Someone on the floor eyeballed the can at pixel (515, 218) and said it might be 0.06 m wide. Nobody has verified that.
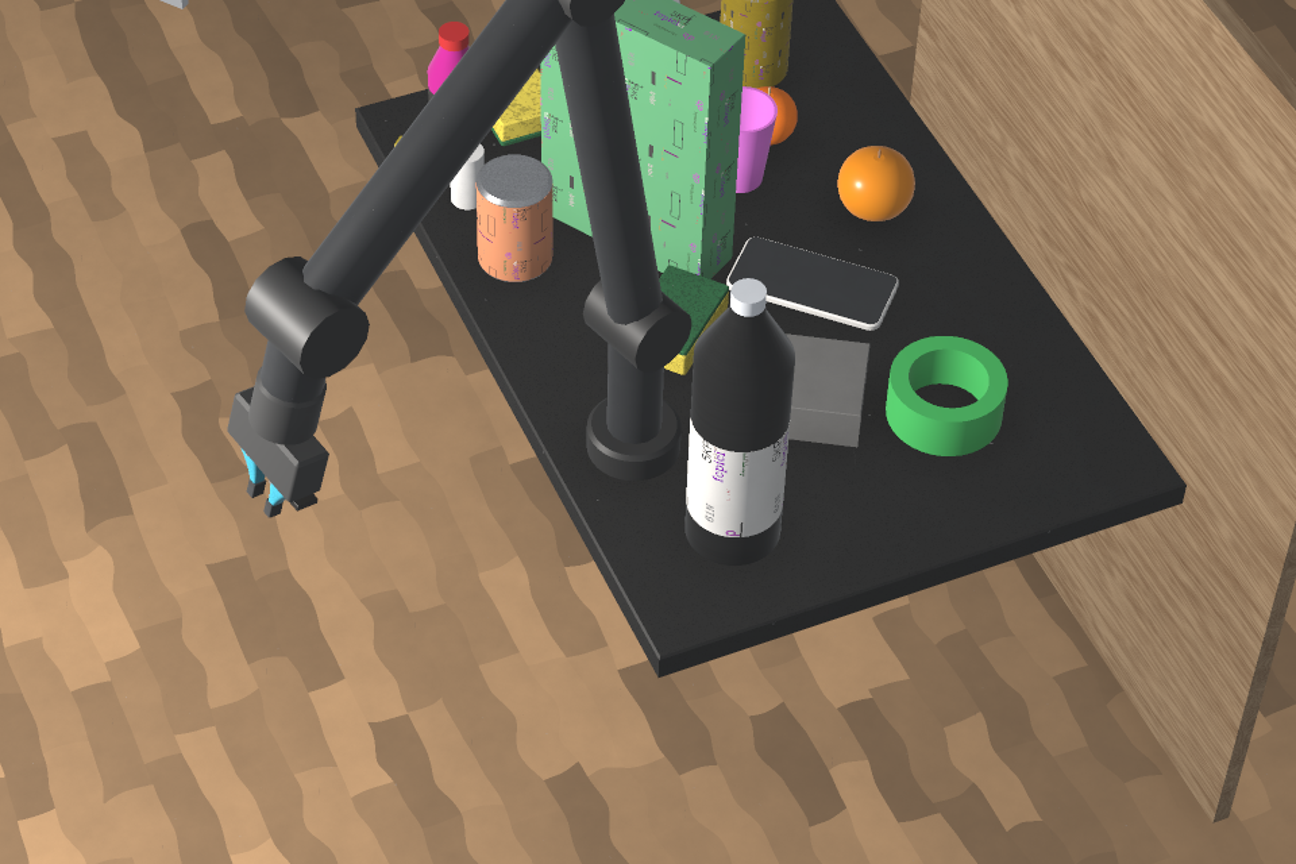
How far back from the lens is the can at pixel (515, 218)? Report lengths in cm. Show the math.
True size ≈ 7.2 cm
Endpoints: (477, 218), (551, 218)
Size in the image = 551 - 477 = 74 px
Focal length ≈ 3120 px
Distance from the camera = focal length × true size / size in the image = 3120 × 7.2 / 74 = 303.6 cm
